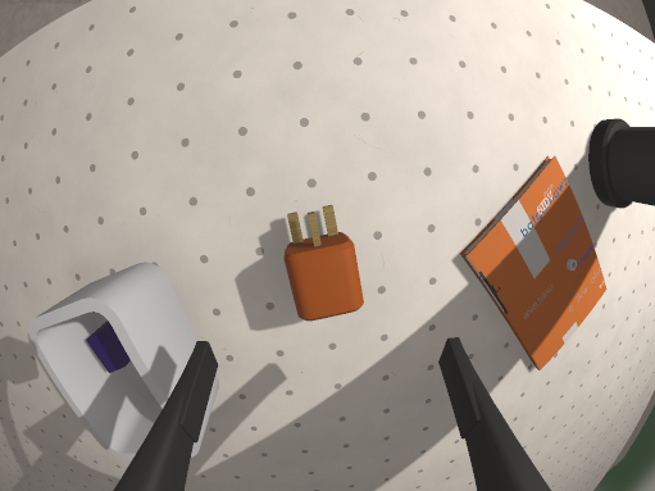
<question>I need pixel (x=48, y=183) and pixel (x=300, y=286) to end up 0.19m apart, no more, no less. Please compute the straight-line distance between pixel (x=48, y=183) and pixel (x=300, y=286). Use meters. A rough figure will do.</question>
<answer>0.22</answer>
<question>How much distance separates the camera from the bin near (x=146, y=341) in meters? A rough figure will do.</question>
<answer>0.15</answer>
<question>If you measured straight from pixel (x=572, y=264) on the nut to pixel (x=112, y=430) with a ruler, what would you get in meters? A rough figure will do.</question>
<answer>0.41</answer>
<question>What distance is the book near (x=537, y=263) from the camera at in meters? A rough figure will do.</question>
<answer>0.21</answer>
